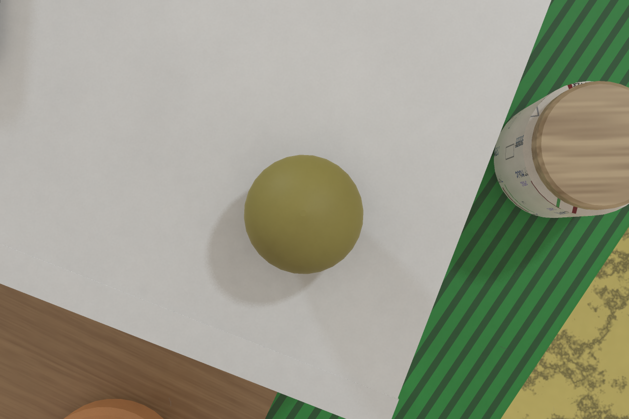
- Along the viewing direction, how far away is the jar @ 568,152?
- about 467 mm
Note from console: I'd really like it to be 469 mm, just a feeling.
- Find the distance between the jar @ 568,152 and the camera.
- about 467 mm
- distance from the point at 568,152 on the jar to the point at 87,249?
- about 266 mm
